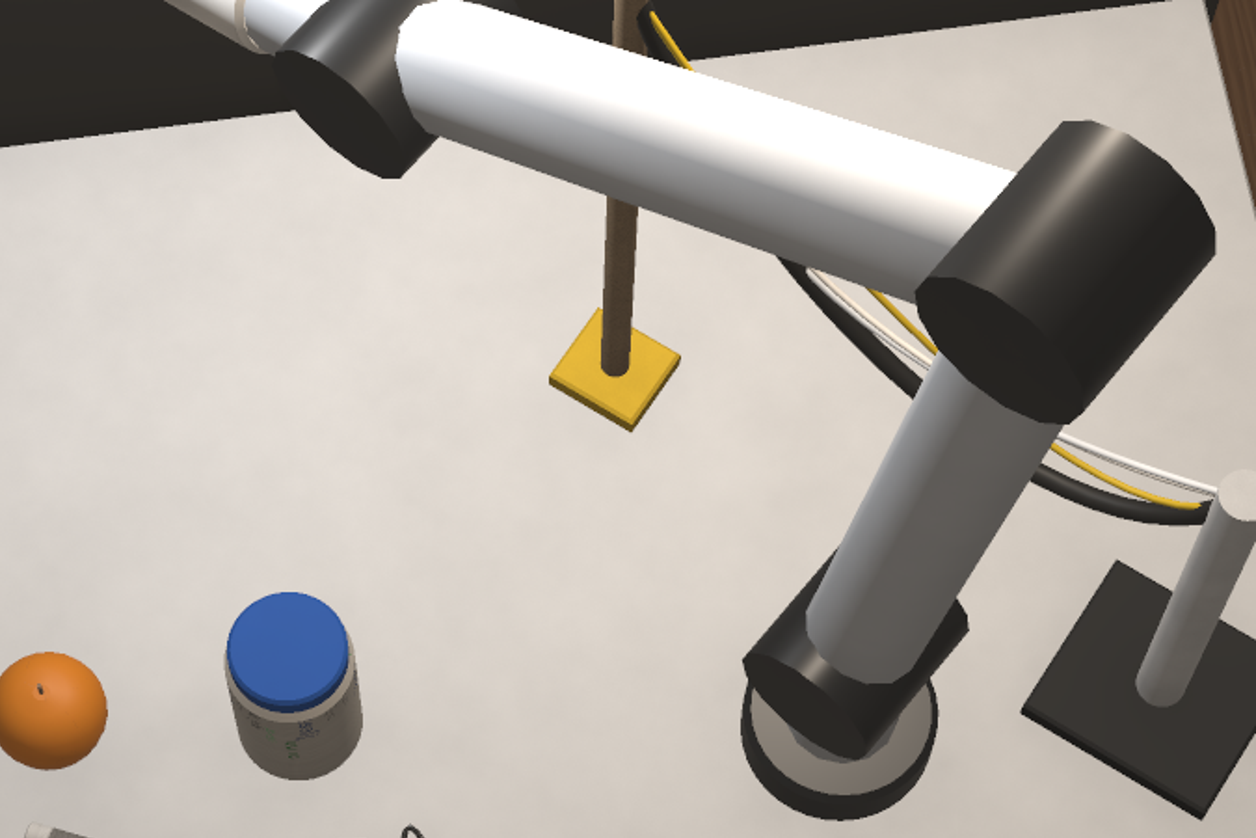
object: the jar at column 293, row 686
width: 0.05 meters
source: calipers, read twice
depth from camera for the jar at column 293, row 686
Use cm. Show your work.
Physical size = 5.0 cm (your figure)
Endpoints: (231, 694), (357, 678)
Apparent size = sqrt((357 - 231)^2 + (694 - 678)^2) = 127 px
Focal length ≈ 3680 px
Distance from the camera = focal length * physical size / apparent size = 3680 * 5.0 / 127 = 144.9 cm
